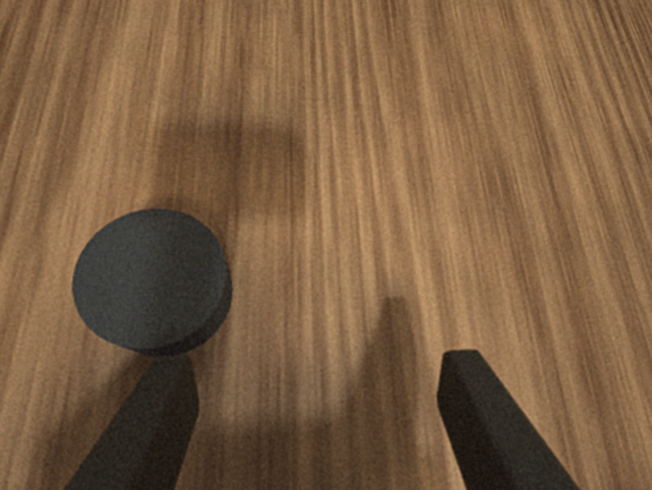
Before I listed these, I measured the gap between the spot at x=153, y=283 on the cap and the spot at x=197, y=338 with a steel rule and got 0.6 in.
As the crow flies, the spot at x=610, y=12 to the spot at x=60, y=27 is 7.8 in.
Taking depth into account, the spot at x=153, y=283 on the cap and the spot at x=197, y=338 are 0.6 in apart.
